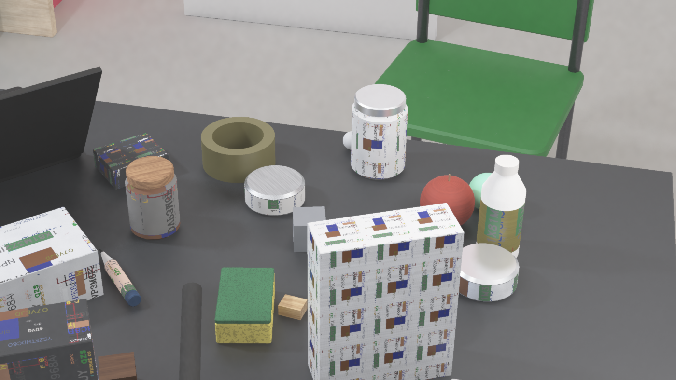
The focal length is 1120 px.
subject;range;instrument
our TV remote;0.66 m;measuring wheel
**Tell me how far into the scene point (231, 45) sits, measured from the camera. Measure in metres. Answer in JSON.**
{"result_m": 3.75}

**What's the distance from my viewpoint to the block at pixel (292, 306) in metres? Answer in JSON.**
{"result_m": 1.37}

